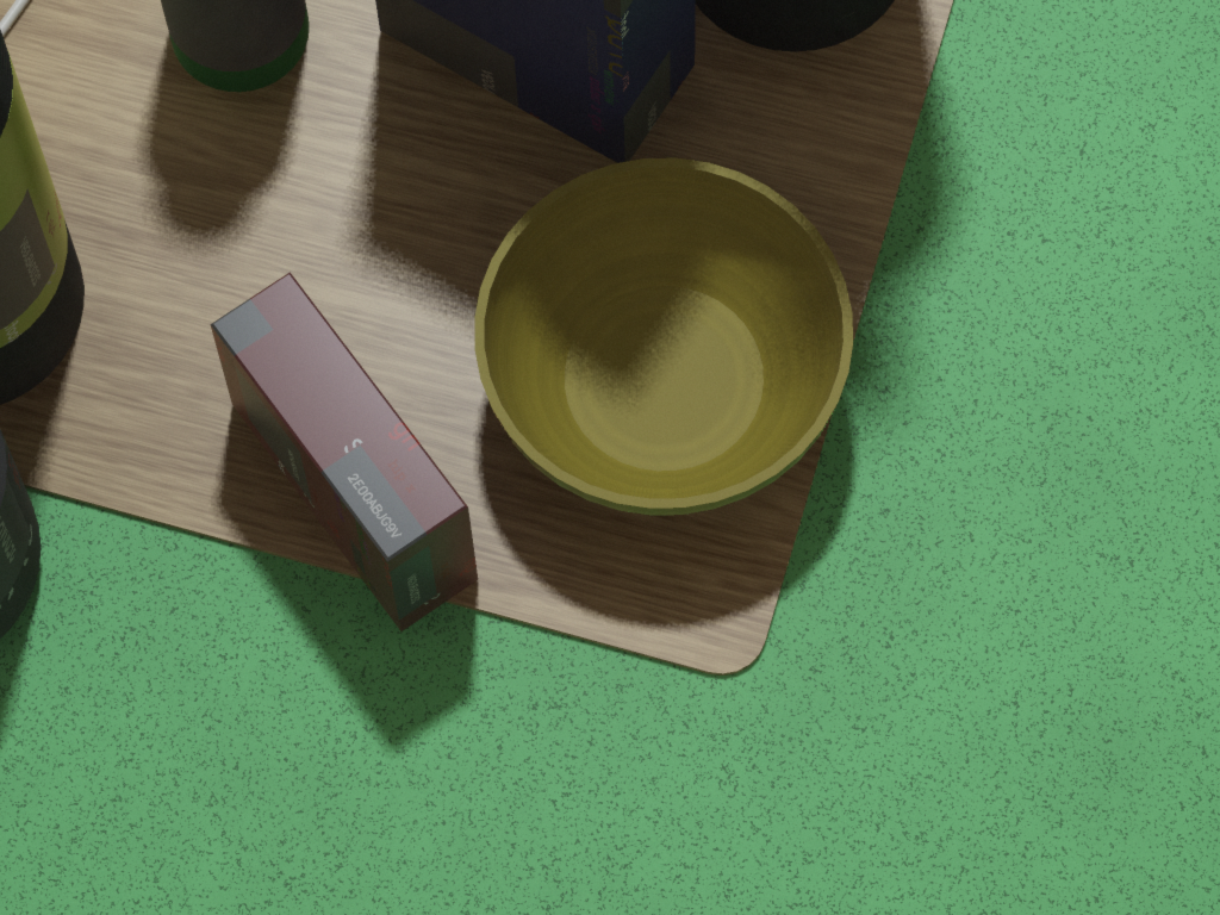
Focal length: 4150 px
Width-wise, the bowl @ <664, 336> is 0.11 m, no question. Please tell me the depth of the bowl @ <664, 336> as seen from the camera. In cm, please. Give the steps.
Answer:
Physical span = 11.0 cm (as stated)
Opposite edges: (474, 337), (852, 337)
Span in pixels = 852 - 474 = 378 px
Depth = focal length * physical span / span in pixels = 4150 * 11.0 / 378 = 120.8 cm
